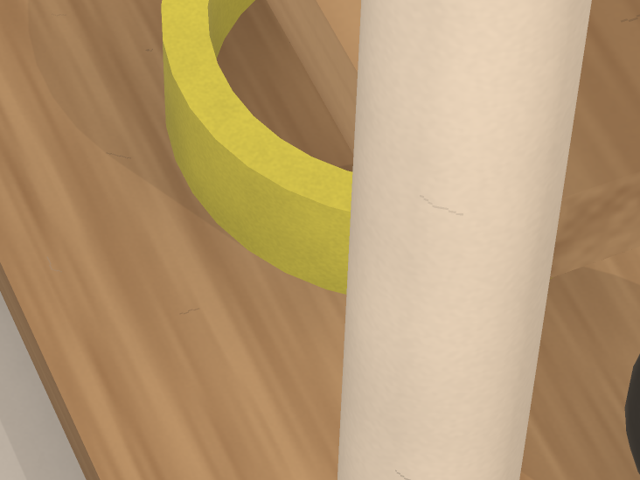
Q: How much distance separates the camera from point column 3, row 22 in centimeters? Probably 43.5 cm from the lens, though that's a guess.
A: It's about 52.7 cm away.
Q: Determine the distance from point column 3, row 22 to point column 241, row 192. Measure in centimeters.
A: About 7 cm.
